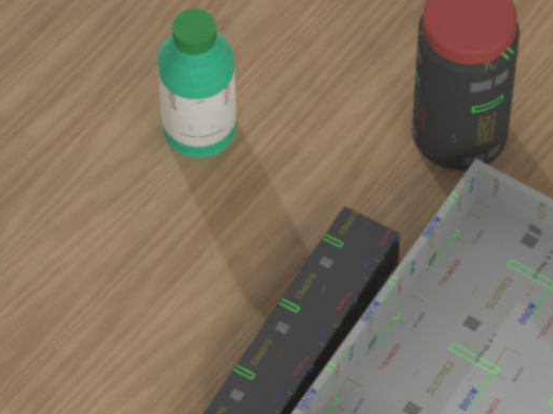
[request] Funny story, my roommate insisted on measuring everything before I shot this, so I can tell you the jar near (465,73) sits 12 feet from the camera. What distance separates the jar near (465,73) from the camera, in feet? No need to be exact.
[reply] 12
